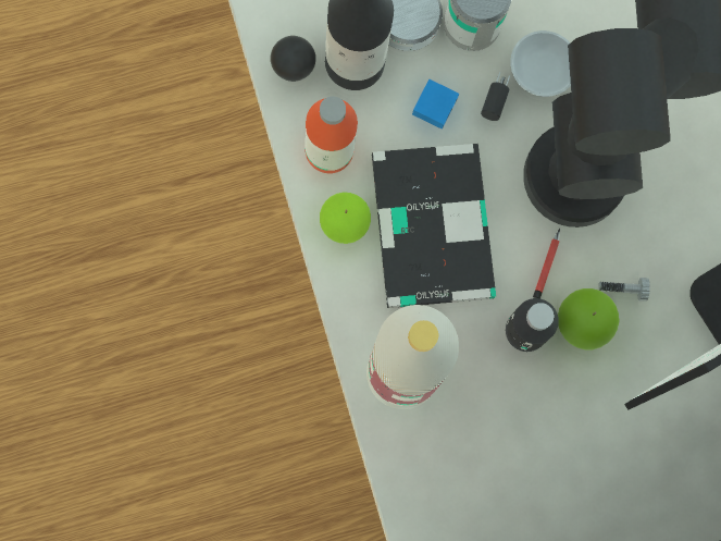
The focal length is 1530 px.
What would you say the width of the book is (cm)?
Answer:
Approximately 13 cm.
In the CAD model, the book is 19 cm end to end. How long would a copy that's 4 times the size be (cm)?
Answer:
That comes to 76 cm.
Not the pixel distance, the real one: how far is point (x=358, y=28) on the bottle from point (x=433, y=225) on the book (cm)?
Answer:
28 cm
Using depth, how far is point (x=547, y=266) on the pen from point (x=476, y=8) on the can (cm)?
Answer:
Straight line: 32 cm.
